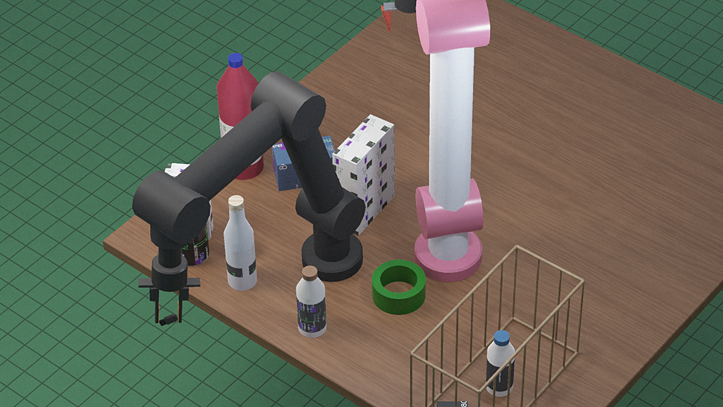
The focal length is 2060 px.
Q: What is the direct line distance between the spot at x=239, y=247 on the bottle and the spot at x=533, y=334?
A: 0.66 metres.
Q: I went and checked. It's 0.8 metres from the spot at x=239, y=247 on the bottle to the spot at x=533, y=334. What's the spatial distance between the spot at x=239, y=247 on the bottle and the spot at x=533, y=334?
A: 0.8 metres.
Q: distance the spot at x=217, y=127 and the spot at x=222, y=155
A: 2.11 metres.
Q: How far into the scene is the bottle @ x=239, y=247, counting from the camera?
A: 5.05 metres.
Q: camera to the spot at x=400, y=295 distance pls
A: 5.06 metres.
